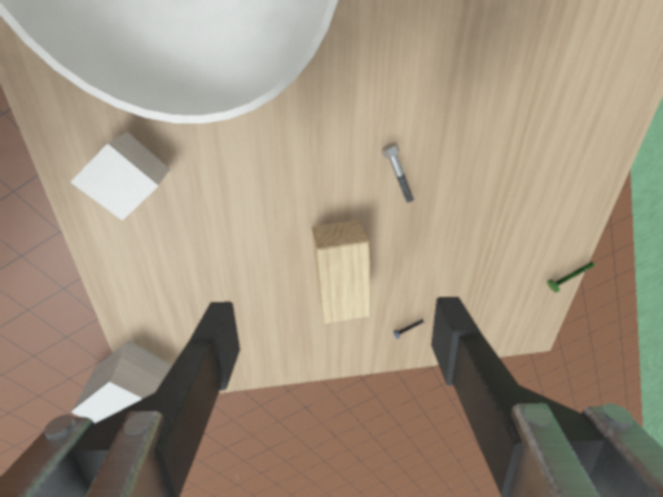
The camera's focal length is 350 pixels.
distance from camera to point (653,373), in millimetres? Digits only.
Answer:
1801
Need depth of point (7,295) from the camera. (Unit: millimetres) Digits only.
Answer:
225
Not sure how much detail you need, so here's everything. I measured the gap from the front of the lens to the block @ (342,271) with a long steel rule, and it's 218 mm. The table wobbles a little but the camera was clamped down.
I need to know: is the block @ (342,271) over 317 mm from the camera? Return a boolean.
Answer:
False
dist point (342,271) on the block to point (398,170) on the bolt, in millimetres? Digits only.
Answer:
71
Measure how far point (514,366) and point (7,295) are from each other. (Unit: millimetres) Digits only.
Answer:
417
